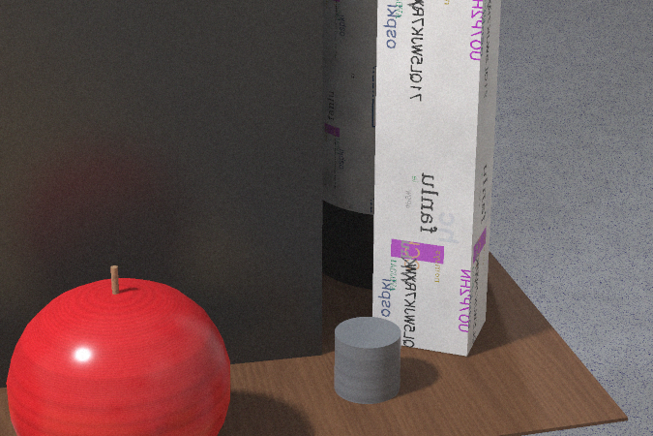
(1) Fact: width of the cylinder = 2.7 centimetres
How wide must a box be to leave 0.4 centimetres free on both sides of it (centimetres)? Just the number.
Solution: 3.5
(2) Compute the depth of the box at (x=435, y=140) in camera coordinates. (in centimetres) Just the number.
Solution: 55.4
